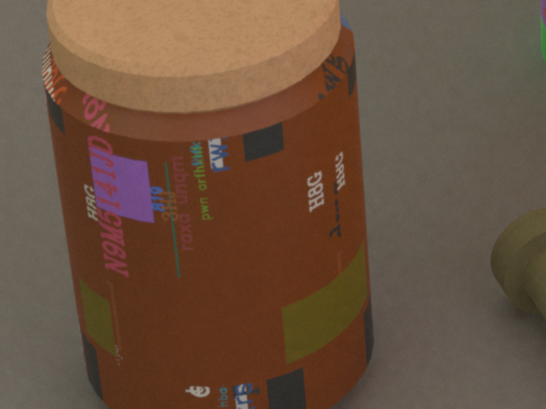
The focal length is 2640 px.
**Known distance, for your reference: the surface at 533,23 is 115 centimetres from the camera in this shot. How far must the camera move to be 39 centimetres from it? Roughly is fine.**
76 centimetres

